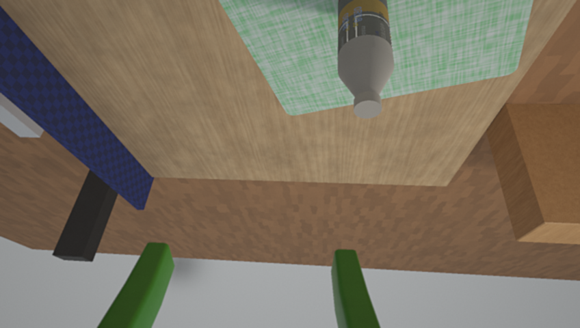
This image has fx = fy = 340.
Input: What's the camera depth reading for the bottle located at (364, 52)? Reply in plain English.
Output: Somewhere near 14.5 inches.
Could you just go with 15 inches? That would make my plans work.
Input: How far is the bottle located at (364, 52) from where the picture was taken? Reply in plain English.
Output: Close to 14.5 inches.
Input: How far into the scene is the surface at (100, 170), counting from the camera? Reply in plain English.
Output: 30.4 inches from the camera.
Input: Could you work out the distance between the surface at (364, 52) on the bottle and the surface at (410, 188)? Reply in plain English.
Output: It's about 92.5 inches.
